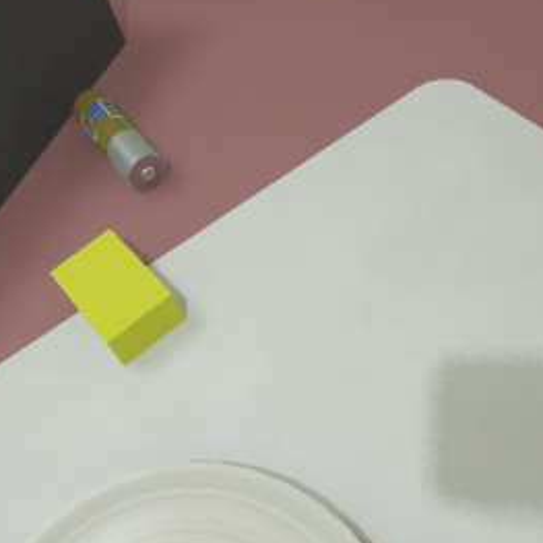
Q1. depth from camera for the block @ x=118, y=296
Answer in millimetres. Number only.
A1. 268

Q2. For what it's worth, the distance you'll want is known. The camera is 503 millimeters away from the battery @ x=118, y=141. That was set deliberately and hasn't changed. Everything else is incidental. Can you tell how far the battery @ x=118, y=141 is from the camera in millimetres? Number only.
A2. 503

